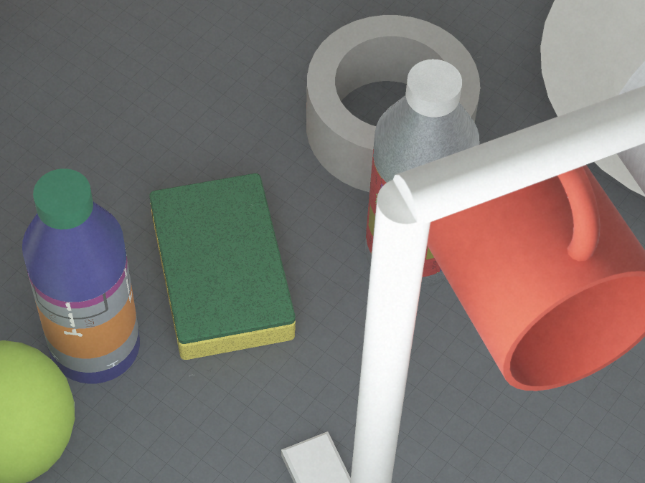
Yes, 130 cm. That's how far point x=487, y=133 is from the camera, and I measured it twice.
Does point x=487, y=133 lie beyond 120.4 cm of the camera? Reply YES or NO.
YES.

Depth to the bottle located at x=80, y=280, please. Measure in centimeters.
104.5 cm.

